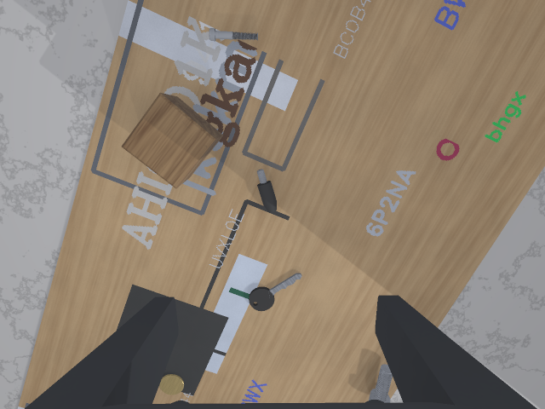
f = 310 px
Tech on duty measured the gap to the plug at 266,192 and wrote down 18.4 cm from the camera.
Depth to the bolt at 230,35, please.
16.4 cm.
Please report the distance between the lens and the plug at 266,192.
18.4 cm.
